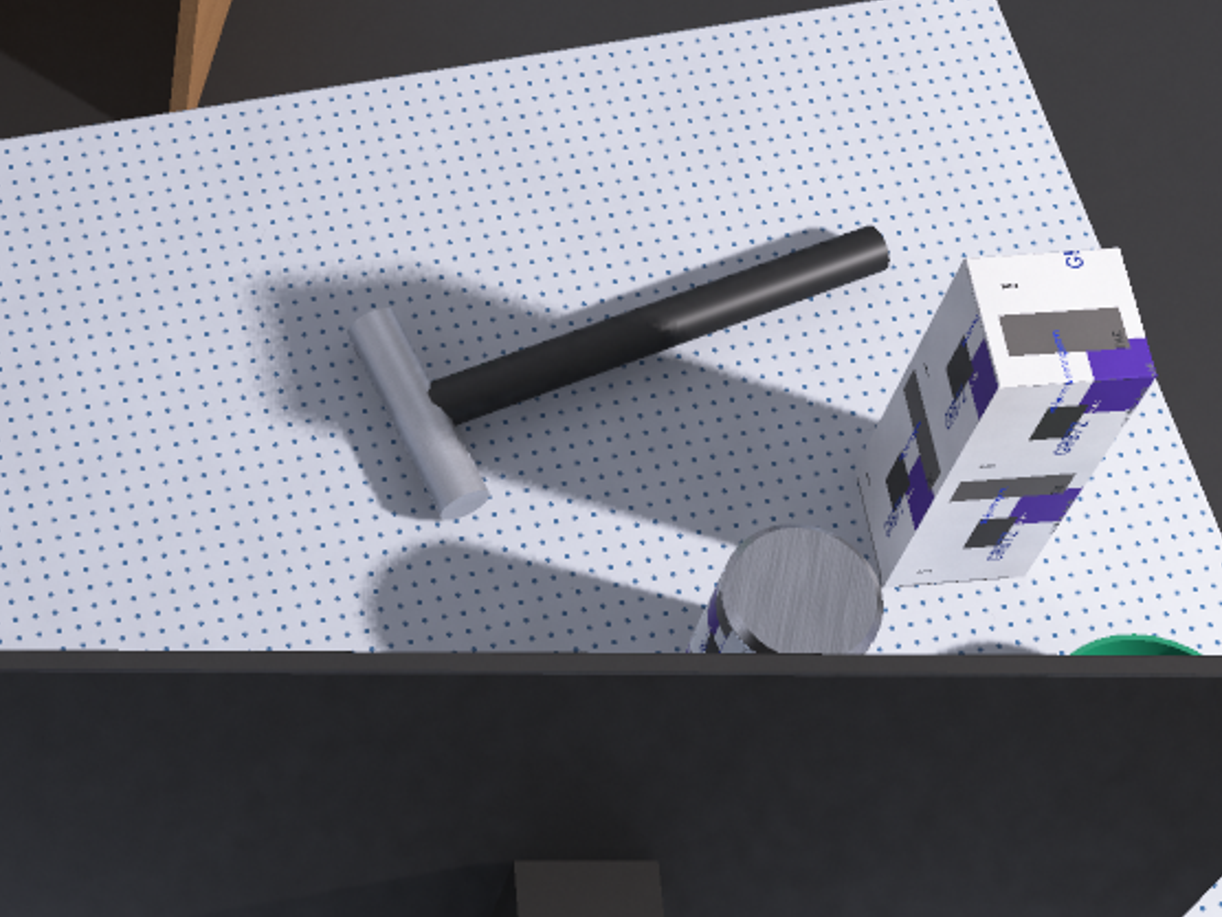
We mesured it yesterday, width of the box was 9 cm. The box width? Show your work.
True size = 9.0 cm (as stated)
There's nothing to calculate: the width is 9.0 cm.
